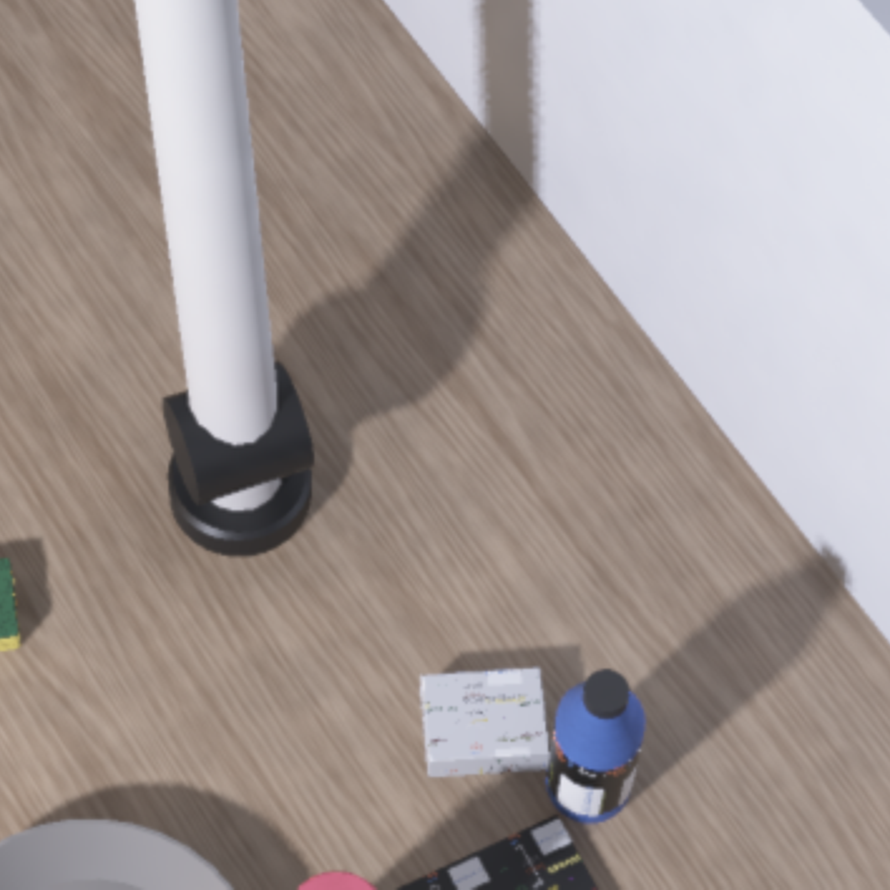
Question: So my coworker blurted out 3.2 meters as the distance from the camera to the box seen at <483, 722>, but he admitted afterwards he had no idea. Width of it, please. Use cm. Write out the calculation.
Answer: Distance from the camera: about 216.8 cm
Endpoints: (422, 726), (543, 718)
Size in the image = sqrt((543 - 422)^2 + (726 - 718)^2) = 121 px
Focal length: about 3160 px
True size = distance from the camera * size in the image / focal length = 216.8 * 121 / 3160 = 8.3 cm
